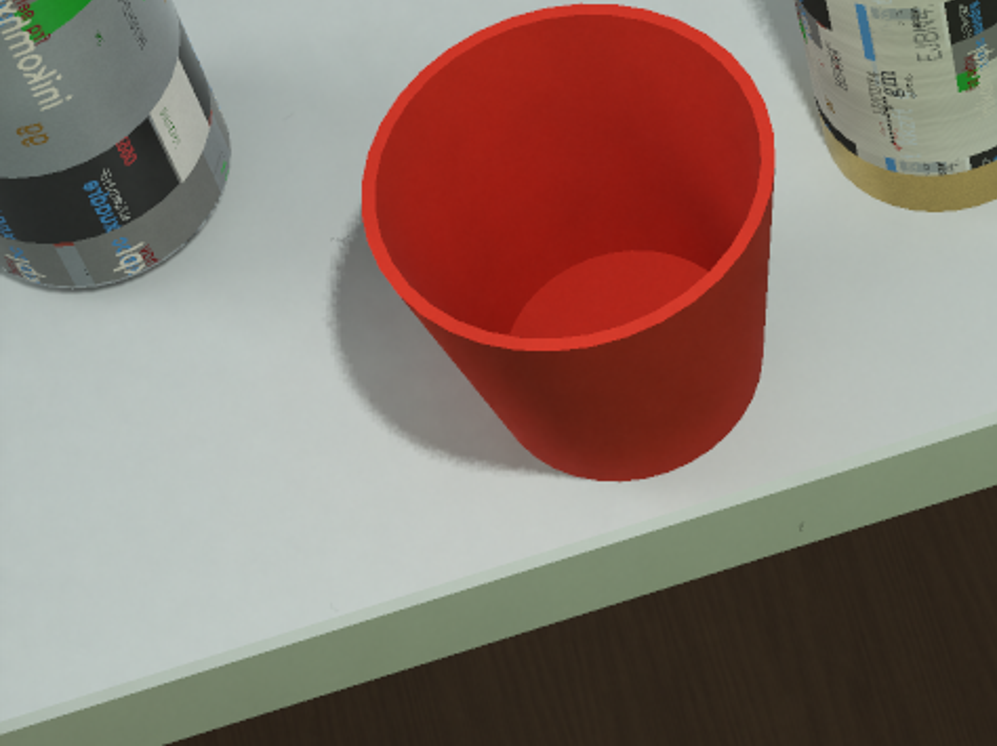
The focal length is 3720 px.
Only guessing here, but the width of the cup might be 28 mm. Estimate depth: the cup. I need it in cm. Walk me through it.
Physical size: about 8.5 cm
Edge pixels: (363, 227), (769, 253)
Size in the image = sqrt((769 - 363)^2 + (253 - 227)^2) = 407 px
Depth = focal length * physical size / size in the image = 3720 * 8.5 / 407 = 77.7 cm
